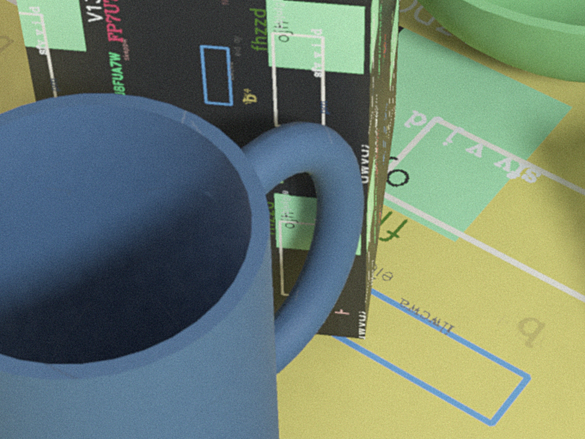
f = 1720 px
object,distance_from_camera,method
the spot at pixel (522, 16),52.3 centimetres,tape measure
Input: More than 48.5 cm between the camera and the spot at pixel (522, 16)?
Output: yes
